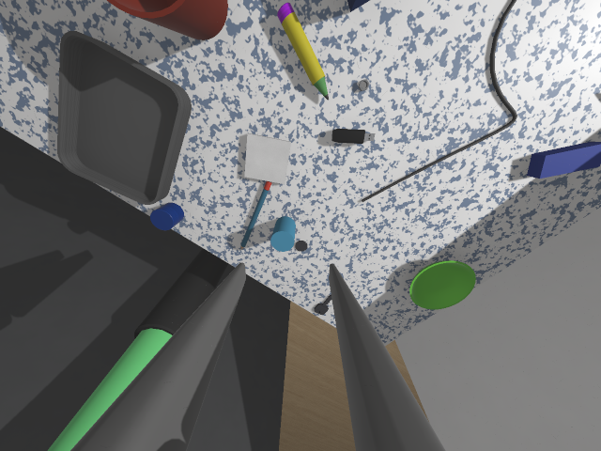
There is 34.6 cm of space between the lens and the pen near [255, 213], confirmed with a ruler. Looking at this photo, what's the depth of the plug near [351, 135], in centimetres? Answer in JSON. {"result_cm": 28.6}
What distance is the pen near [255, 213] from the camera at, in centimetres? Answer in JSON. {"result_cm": 34.6}
